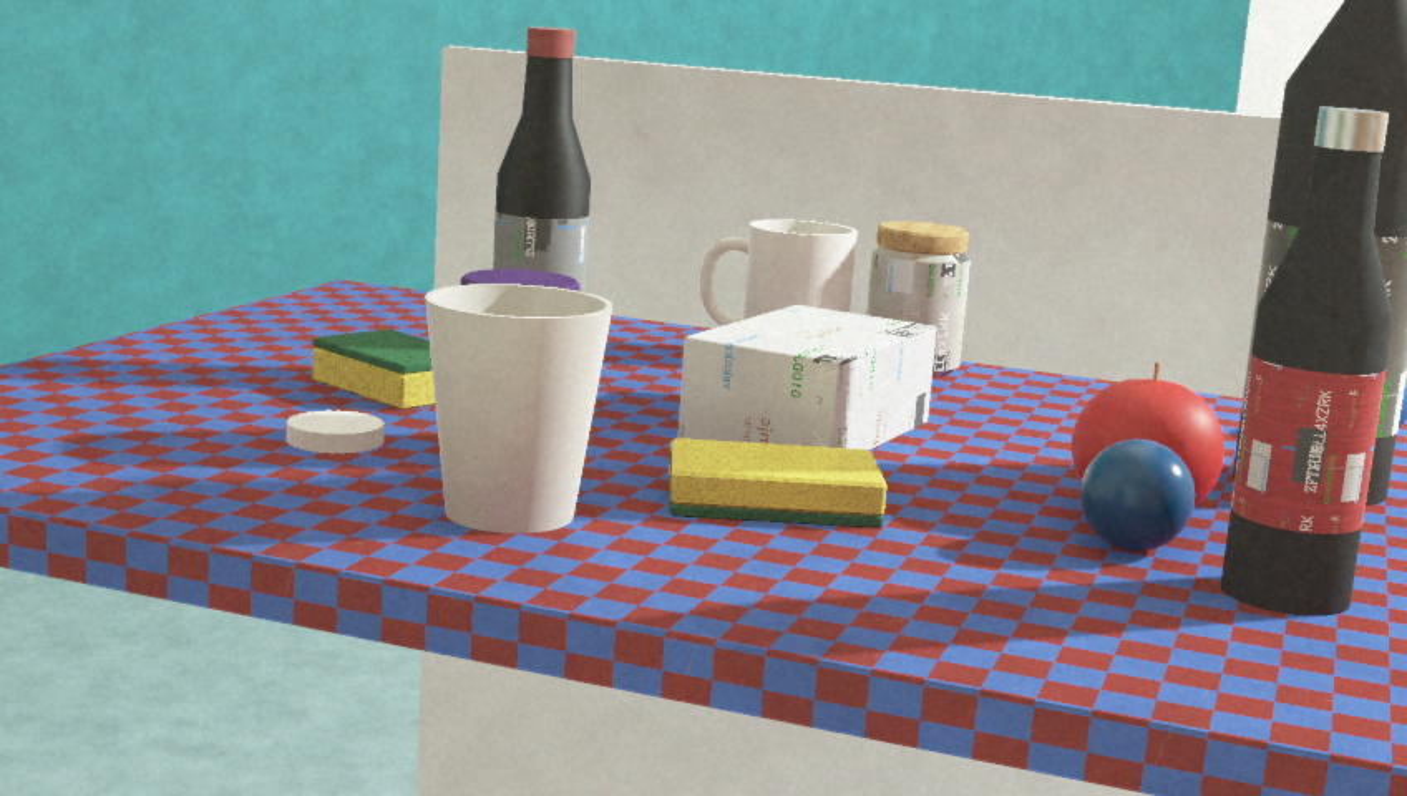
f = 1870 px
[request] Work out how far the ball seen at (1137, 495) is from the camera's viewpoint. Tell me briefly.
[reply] The z-distance from the camera to the ball seen at (1137, 495) is 922 mm.
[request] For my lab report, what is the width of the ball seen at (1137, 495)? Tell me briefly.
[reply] Edge to edge, the ball seen at (1137, 495) spans 55 mm.
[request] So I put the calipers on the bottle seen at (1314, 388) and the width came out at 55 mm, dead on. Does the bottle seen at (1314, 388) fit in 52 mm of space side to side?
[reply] no
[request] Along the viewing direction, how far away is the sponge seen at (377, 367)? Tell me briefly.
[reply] Relative to the camera, the sponge seen at (377, 367) sits at a depth of 1092 mm.
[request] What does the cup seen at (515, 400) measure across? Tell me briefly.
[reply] The cup seen at (515, 400) measures 71 mm across.
